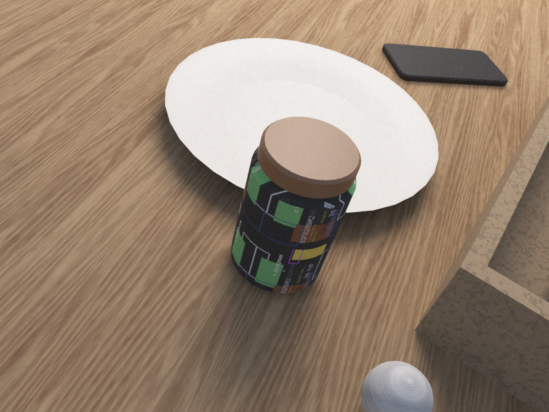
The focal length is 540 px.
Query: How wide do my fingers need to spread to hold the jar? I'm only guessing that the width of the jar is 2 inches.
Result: 2.6 inches
